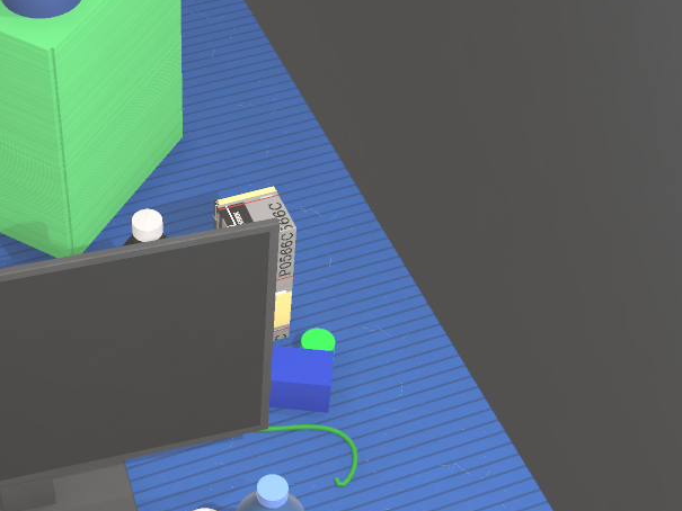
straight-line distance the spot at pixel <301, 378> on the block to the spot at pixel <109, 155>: 0.38 meters
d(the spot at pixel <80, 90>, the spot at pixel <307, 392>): 0.42 meters
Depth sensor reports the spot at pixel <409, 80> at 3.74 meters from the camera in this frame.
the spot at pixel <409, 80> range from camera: 3.74 meters
